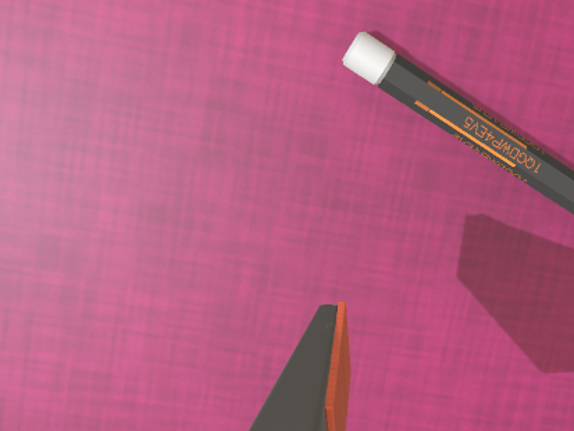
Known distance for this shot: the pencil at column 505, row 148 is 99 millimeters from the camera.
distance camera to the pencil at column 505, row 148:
99 millimeters
